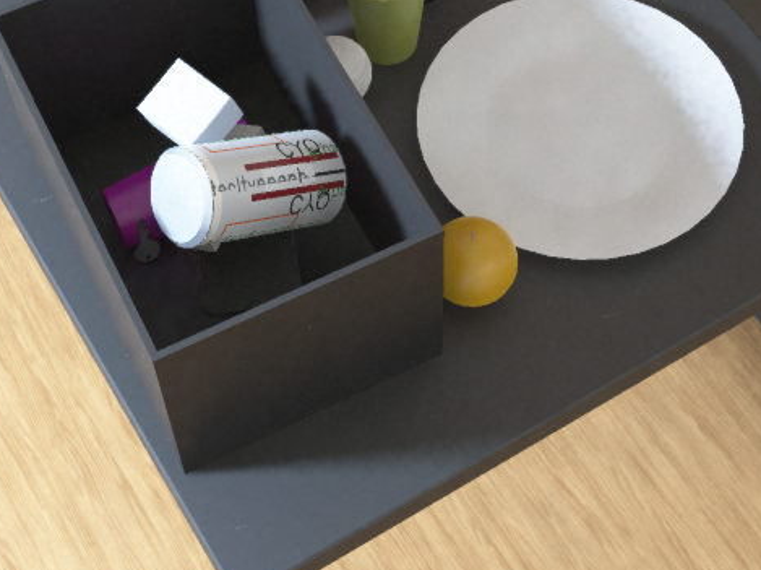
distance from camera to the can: 1138mm.
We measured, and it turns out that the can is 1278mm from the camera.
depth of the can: 1278mm.
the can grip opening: 72mm.
